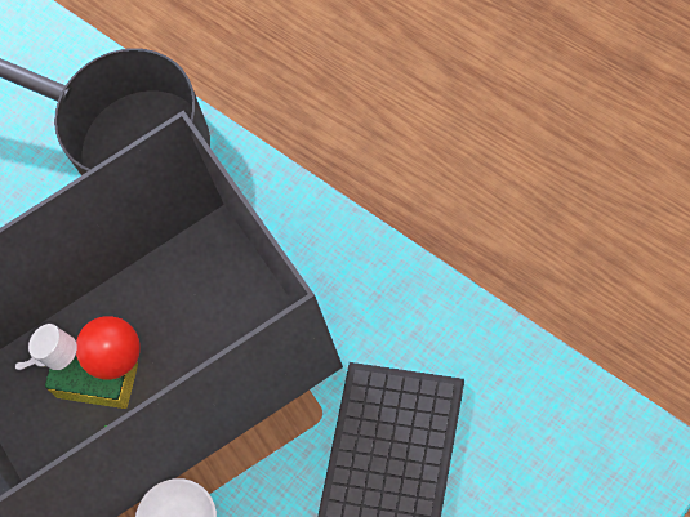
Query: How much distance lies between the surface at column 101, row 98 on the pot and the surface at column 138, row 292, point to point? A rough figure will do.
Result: 26 cm
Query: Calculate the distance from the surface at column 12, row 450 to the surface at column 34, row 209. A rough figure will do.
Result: 31 cm
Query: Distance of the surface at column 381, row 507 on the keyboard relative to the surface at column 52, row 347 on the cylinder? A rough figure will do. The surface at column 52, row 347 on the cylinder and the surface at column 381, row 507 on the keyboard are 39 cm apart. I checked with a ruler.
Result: 39 cm
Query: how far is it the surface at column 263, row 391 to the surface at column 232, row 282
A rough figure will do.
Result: 18 cm
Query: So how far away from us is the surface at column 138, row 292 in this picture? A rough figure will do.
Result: 164 cm
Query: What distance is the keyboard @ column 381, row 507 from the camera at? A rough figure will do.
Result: 149 cm
